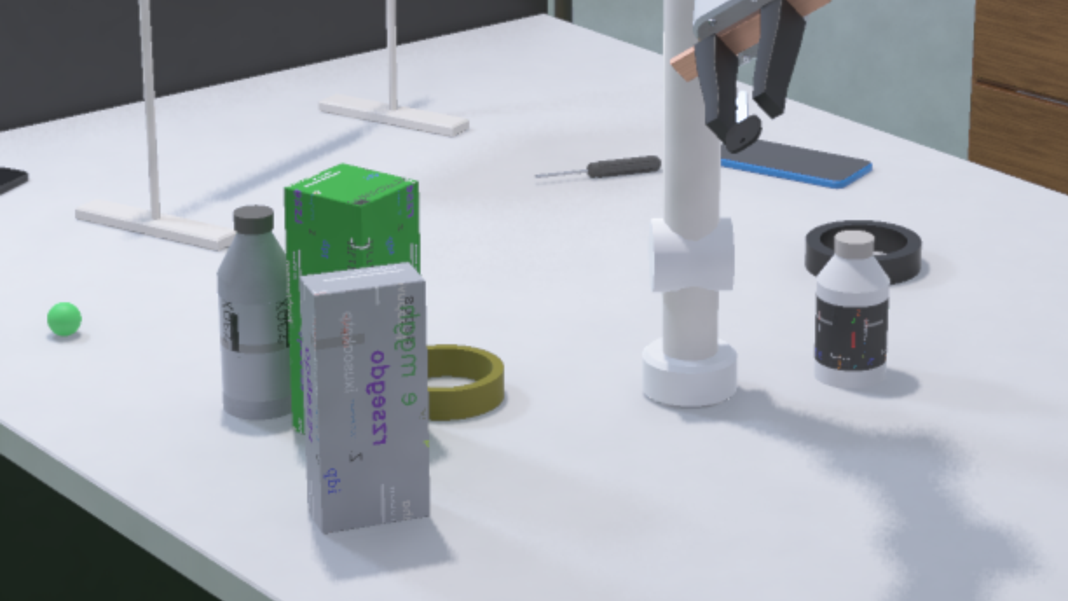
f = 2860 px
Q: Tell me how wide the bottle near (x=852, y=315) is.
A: 0.06 m.
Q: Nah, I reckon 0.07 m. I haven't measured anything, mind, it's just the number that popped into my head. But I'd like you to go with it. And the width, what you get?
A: 0.06 m.
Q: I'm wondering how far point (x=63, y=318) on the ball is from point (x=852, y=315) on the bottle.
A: 0.63 m.
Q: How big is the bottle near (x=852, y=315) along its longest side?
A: 0.12 m.
